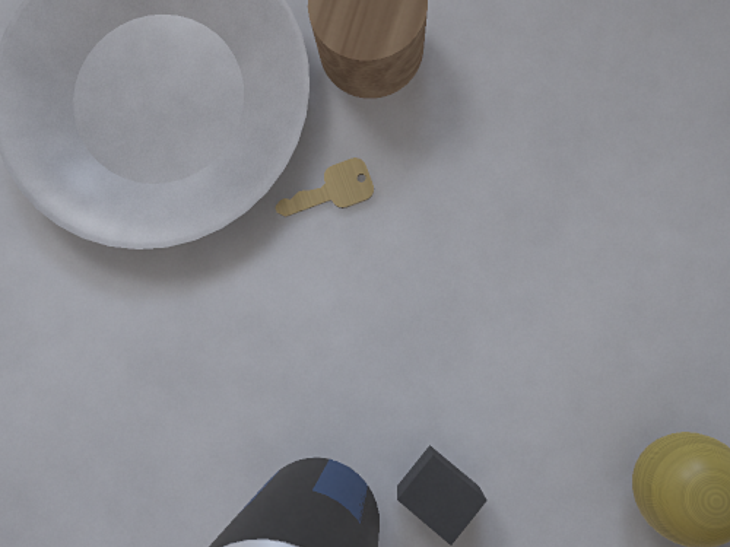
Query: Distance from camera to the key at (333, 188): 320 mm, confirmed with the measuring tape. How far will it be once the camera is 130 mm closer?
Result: 190 mm
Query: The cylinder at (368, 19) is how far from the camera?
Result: 283 mm
